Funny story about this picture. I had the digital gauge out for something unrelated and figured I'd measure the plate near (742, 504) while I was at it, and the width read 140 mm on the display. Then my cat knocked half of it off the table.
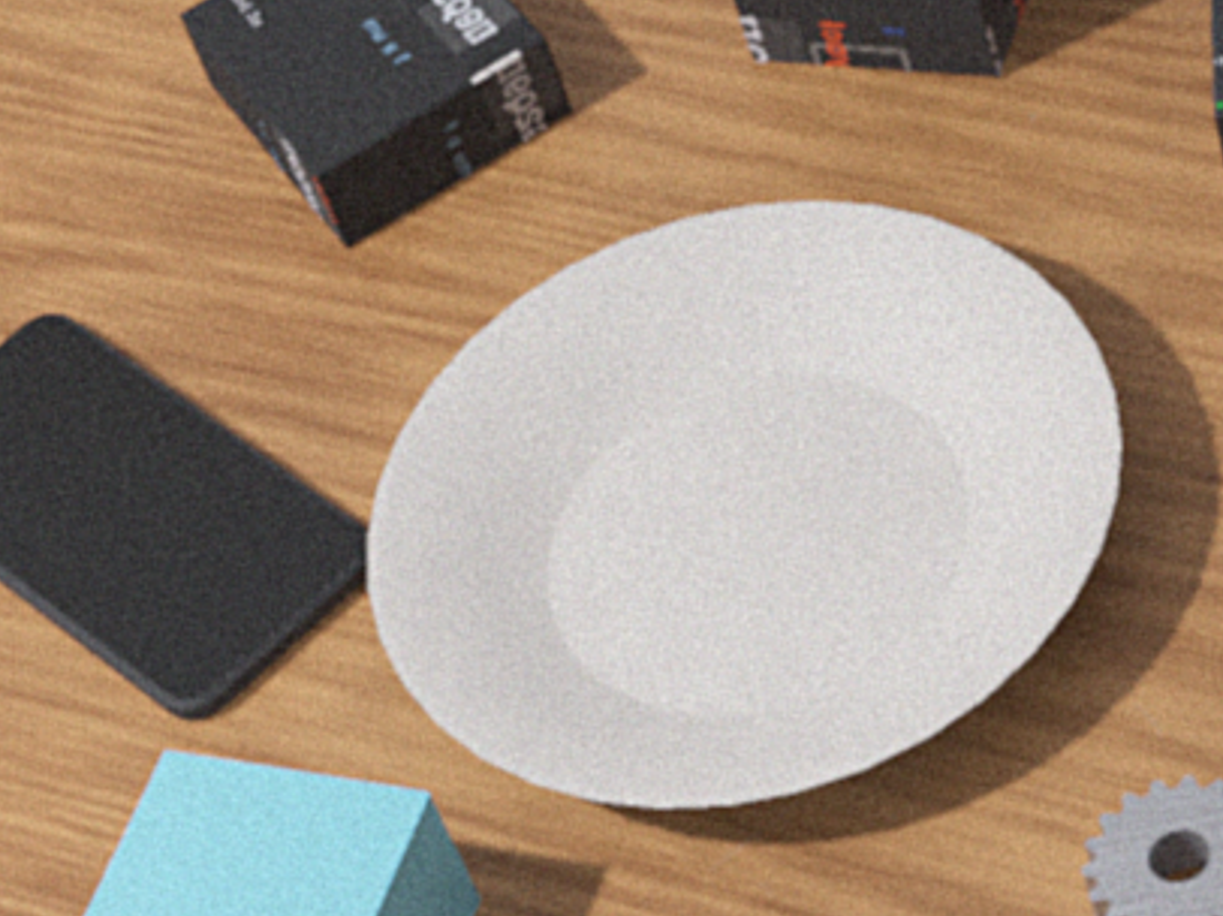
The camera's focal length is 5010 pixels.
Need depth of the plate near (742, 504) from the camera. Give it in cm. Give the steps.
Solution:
Real size = 14.0 cm (given)
Edge pixels: (403, 674), (1087, 332)
Size in pixels = √((1087 - 403)² + (674 - 332)²) = 765 px
Depth = focal length × real size / size in pixels = 5010 × 14.0 / 765 = 91.7 cm
